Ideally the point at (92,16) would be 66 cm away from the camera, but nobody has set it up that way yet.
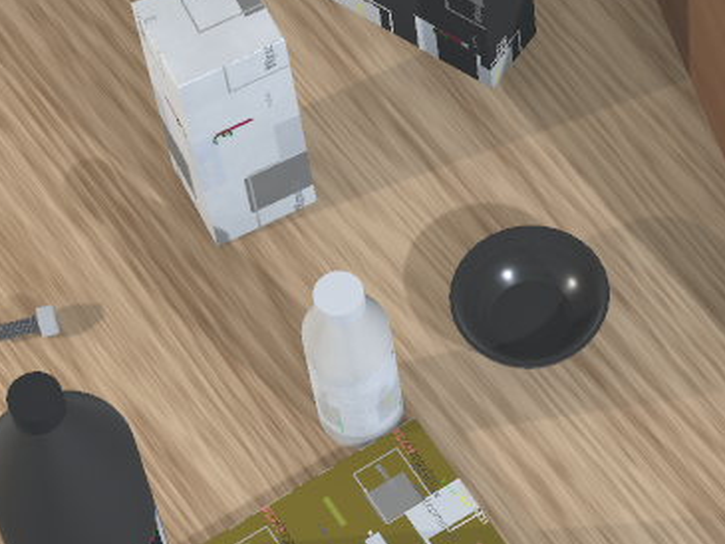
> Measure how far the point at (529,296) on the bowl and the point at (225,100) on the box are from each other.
24 cm.
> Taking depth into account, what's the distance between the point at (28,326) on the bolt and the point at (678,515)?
43 cm.
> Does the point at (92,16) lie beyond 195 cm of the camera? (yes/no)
Yes.
